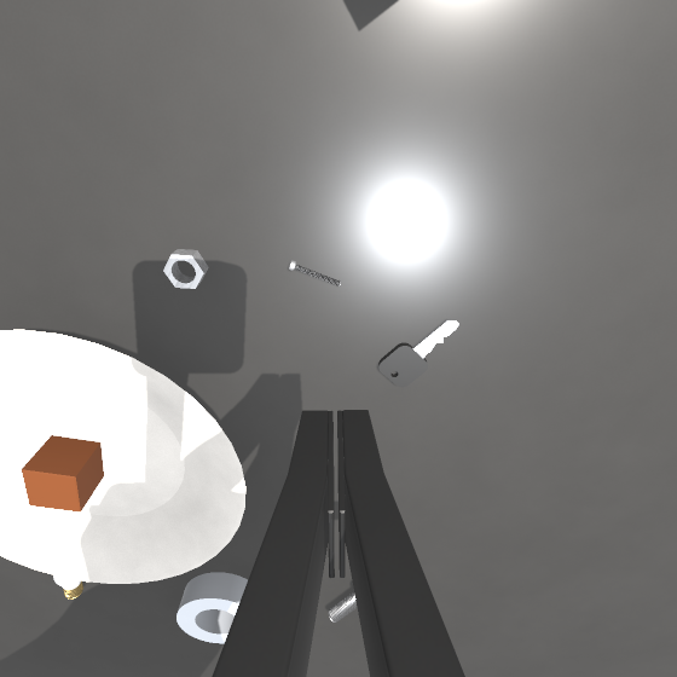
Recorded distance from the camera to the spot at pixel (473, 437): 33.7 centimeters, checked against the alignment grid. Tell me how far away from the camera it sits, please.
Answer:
33.7 centimeters.
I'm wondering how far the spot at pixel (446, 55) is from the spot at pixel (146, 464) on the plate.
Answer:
35 centimeters.
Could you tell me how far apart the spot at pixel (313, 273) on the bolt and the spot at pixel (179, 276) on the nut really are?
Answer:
8.5 centimeters.
